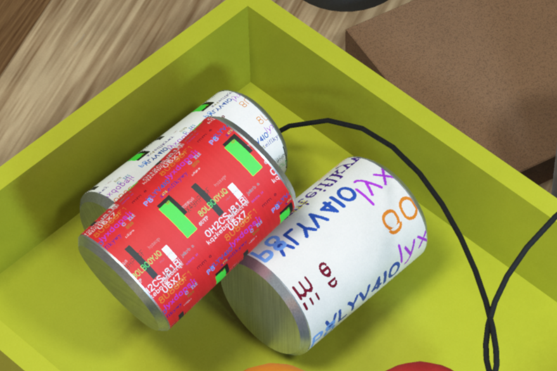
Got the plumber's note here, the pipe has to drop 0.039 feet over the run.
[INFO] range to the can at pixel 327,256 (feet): 4.5
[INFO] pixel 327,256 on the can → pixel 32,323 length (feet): 0.6
